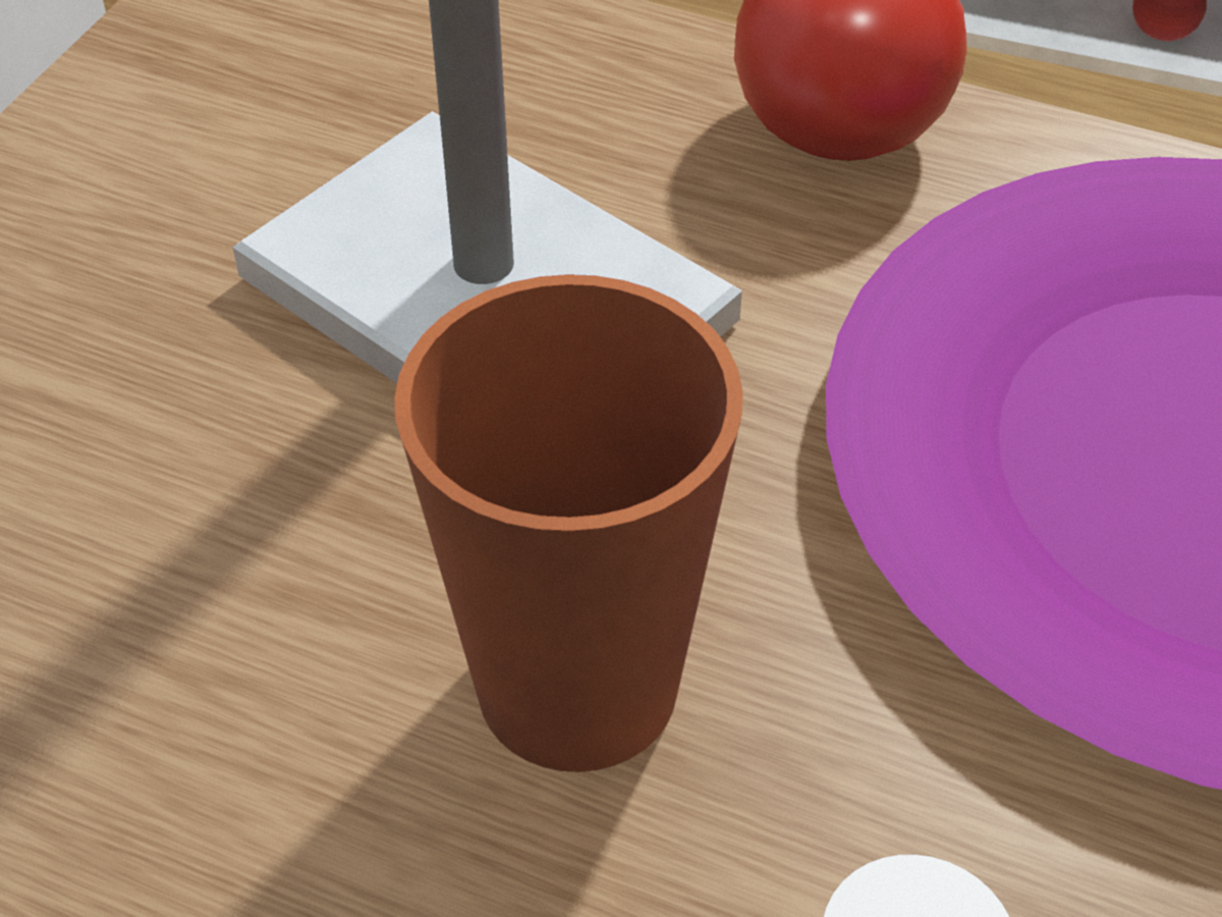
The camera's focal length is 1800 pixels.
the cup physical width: 2.4 inches
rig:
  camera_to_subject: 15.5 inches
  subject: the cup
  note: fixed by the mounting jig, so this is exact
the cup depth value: 15.5 inches
